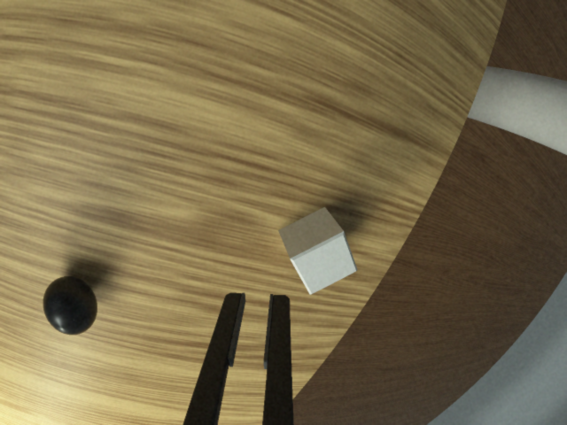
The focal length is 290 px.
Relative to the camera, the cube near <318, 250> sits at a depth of 15 cm.
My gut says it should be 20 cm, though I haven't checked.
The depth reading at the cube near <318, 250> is 15 cm.
